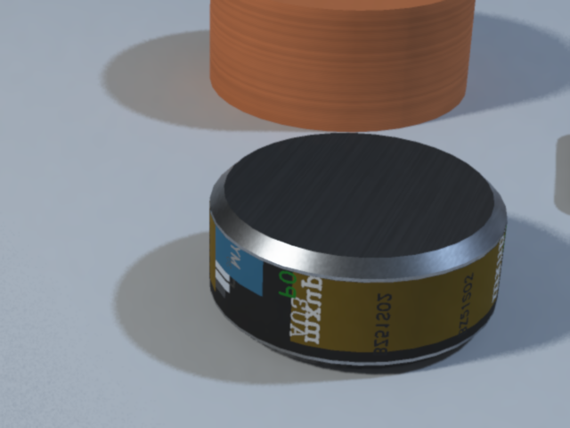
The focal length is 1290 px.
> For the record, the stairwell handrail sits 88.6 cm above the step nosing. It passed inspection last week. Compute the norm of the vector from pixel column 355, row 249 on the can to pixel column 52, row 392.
Approximately 8.8 cm
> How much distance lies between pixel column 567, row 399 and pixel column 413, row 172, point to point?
Approximately 8.1 cm
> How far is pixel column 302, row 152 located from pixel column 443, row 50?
Approximately 12 cm
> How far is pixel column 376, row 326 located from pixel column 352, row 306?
Approximately 0.9 cm
